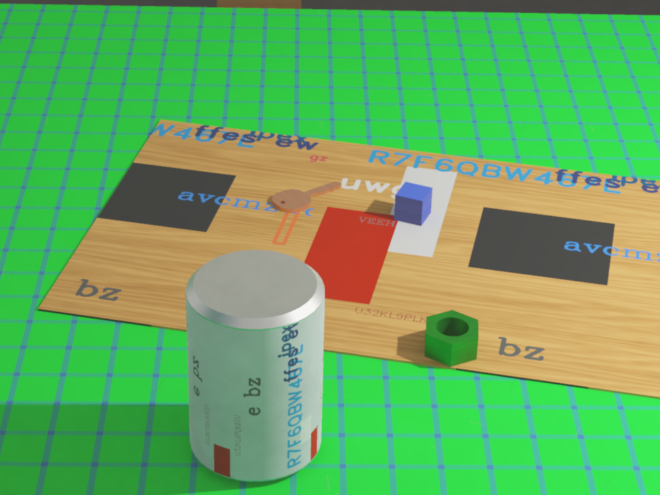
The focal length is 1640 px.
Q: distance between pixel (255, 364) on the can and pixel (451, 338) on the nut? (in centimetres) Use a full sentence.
Between pixel (255, 364) on the can and pixel (451, 338) on the nut, the distance is 17.7 cm.
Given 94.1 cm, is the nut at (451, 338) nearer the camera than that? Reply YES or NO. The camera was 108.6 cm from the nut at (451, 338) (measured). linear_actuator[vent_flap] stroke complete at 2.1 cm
NO
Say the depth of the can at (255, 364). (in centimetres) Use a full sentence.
The can at (255, 364) has a depth from the camera of 93.7 cm.
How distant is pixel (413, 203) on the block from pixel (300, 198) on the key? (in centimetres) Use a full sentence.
From pixel (300, 198) on the key to pixel (413, 203) on the block it is 9.2 cm.
